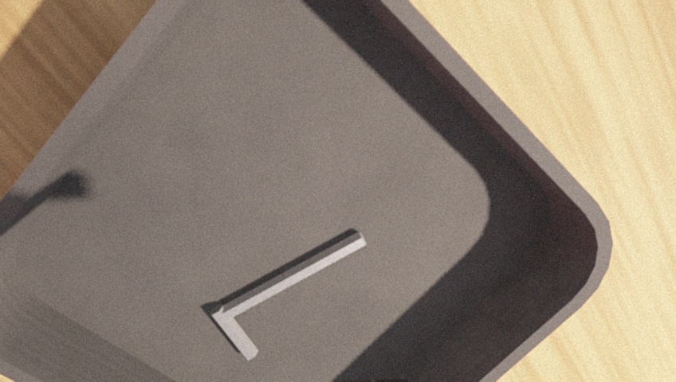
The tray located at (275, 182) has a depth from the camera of 180 mm.
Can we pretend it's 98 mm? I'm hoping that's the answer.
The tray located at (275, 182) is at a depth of 180 mm.
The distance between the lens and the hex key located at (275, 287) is 188 mm.
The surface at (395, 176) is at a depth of 184 mm.
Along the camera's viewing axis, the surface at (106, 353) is 189 mm out.
